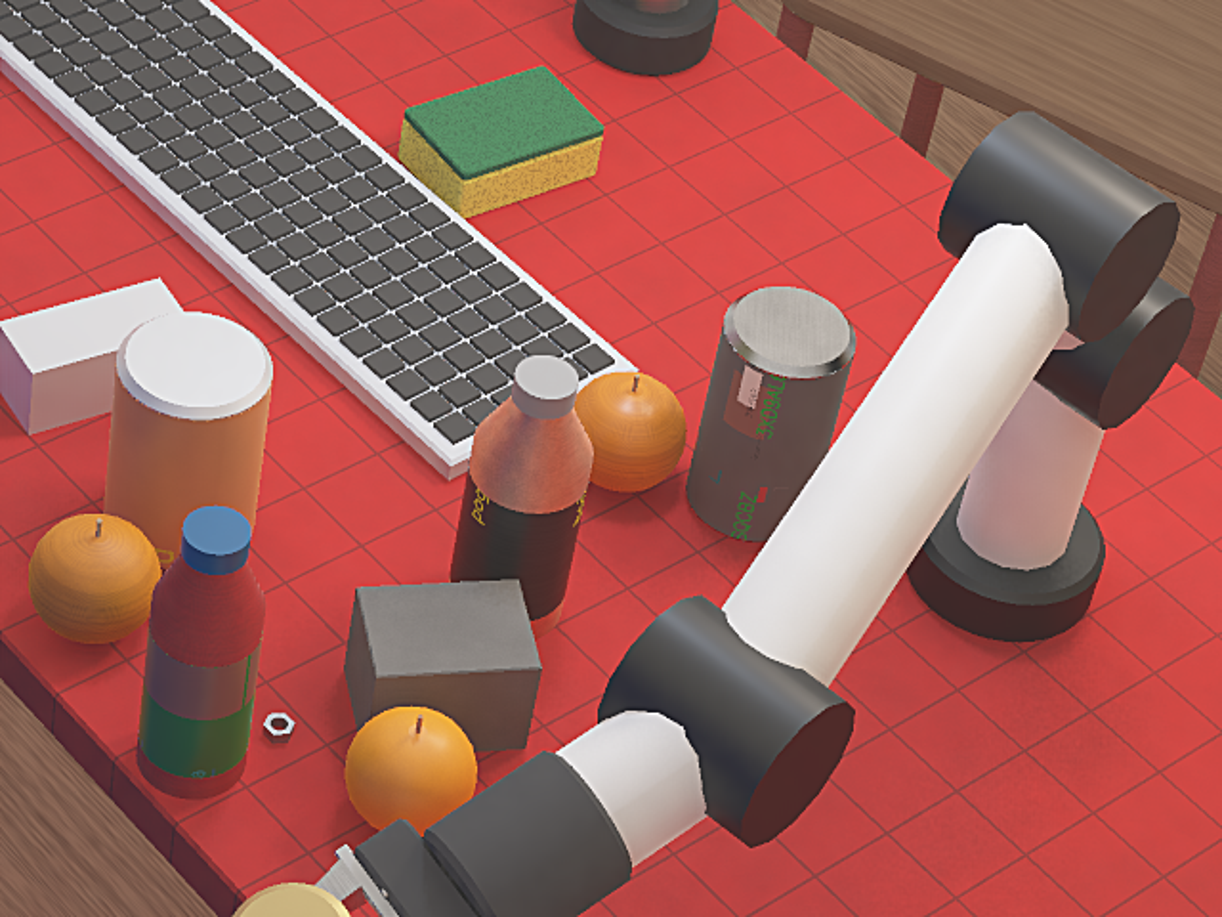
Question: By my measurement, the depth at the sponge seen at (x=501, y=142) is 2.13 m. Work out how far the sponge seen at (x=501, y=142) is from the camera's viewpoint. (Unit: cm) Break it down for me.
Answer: Depth = 213.0 cm (as stated)
Answer: 213.0 cm
